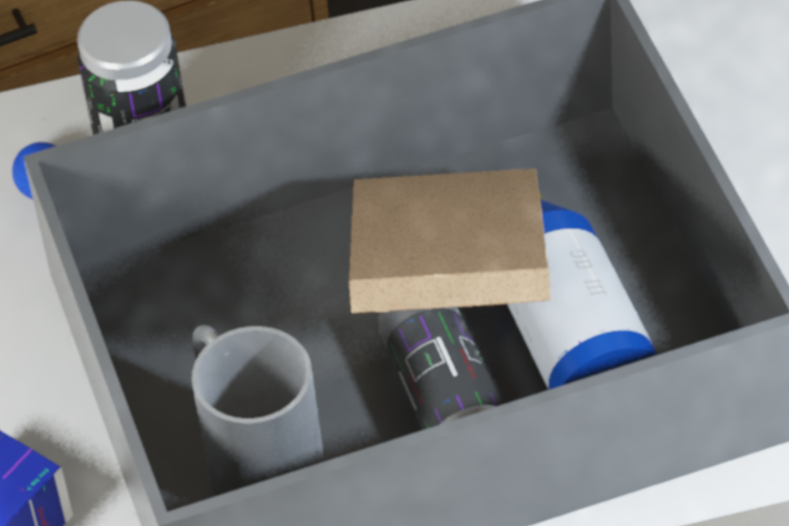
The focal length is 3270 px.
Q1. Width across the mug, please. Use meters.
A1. It measures about 0.07 metres.

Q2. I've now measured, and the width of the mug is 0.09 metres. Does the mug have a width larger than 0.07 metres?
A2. yes

